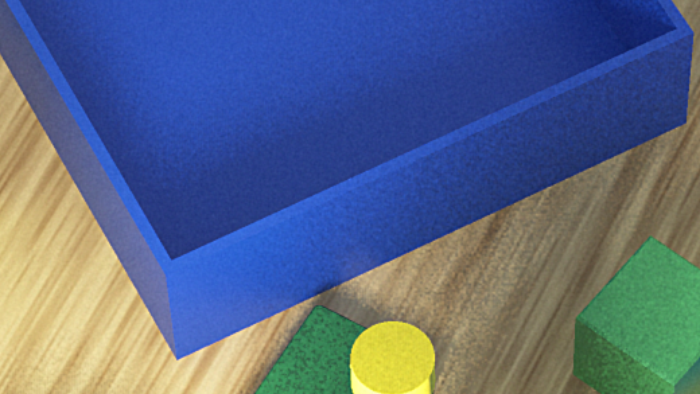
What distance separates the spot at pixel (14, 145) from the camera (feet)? 6
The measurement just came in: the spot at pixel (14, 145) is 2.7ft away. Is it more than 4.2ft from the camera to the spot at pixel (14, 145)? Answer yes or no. no
